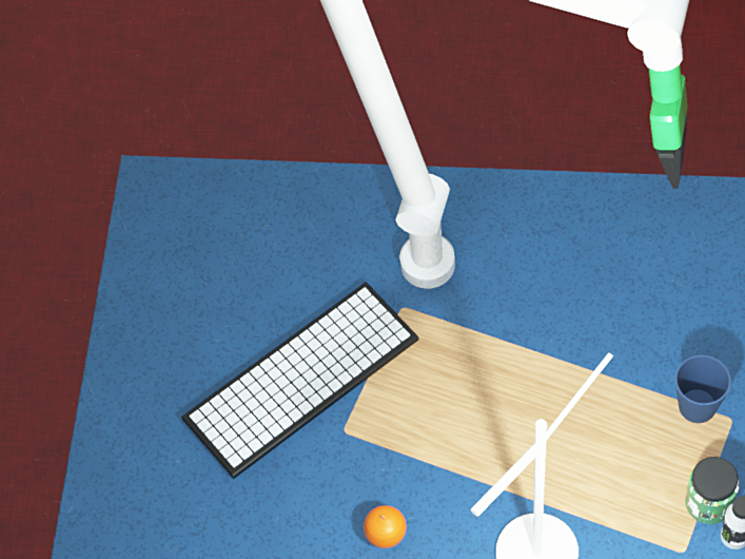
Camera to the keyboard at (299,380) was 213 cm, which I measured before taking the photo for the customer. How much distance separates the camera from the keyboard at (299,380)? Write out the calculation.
Distance ≈ 213.0 cm (as stated)
Answer: 213.0 cm
